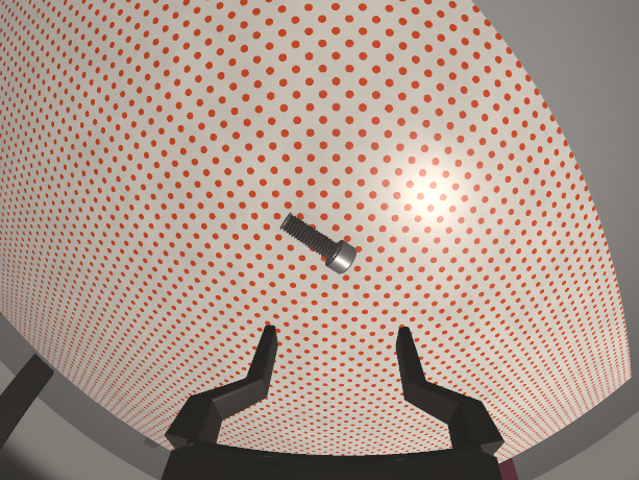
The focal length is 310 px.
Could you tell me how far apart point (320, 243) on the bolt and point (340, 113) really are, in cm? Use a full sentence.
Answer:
Point (320, 243) on the bolt and point (340, 113) are 9.9 centimeters apart.
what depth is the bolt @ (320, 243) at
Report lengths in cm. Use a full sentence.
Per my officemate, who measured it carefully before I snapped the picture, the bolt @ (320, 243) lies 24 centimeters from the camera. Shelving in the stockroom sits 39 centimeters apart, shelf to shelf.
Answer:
The depth of the bolt @ (320, 243) is 24 centimeters.
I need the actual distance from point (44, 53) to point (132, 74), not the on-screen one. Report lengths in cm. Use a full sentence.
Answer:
Measured point to point, point (44, 53) and point (132, 74) are 13.6 centimeters apart.
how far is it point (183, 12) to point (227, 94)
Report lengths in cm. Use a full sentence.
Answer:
Measured point to point, point (183, 12) and point (227, 94) are 8.2 centimeters apart.
